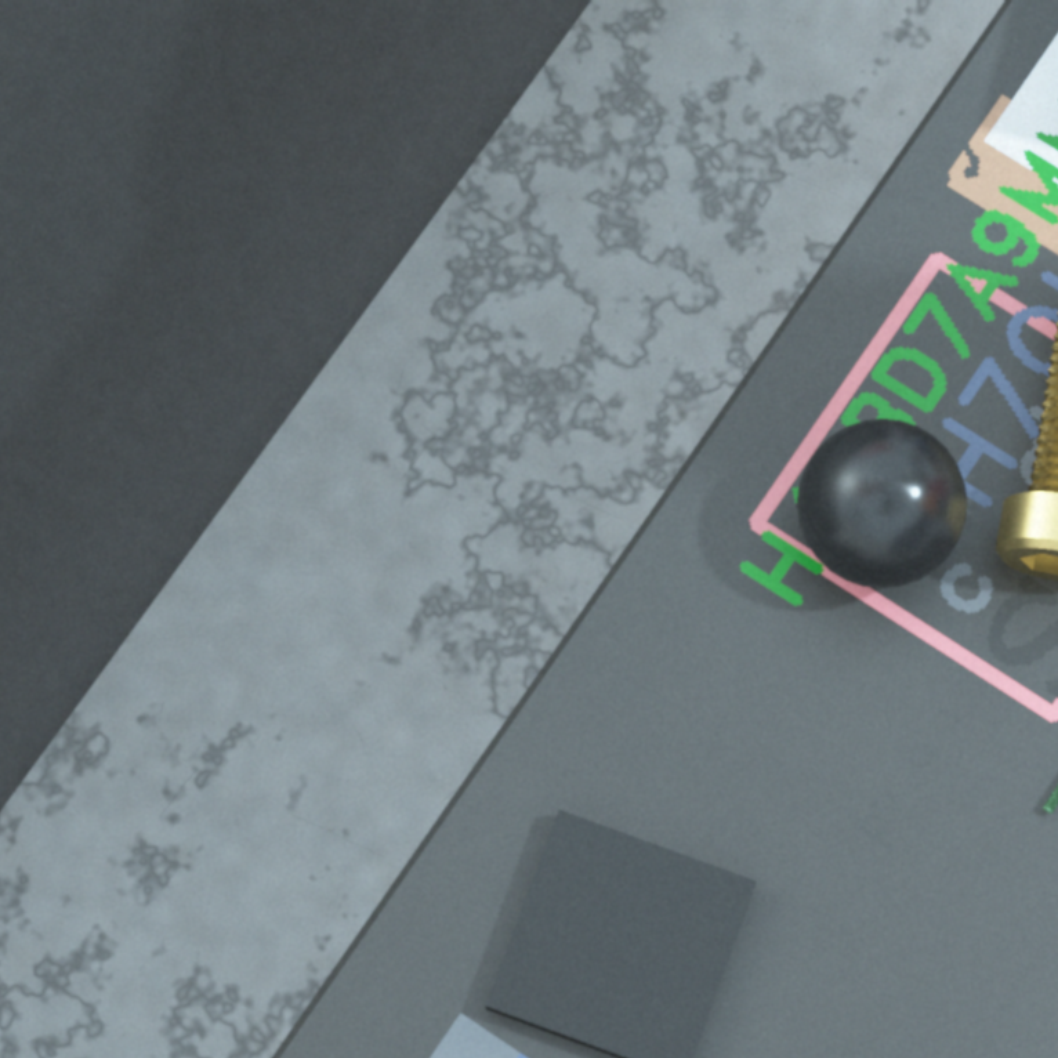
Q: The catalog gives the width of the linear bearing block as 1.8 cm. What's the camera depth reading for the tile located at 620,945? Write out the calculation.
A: Actual size ≈ 5.2 cm
Edge pixels: (522, 909), (720, 982)
Size in the image = √((720 − 522)² + (982 − 909)²) = 211 px
Focal length ≈ 3570 px
Depth = focal length × actual size / size in the image = 3570 × 5.2 / 211 = 88.0 cm
